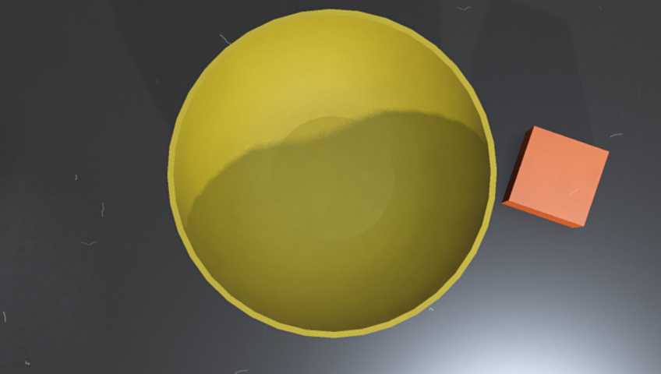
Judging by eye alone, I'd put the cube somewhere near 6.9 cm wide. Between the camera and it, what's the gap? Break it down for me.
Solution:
Physical size: about 4.6 cm
Opposite edges: (514, 163), (595, 191)
Apparent size = sqrt((595 - 514)^2 + (191 - 163)^2) = 86 px
Focal length: about 1760 px
Depth = focal length * physical size / apparent size = 1760 * 4.6 / 86 = 94.1 cm
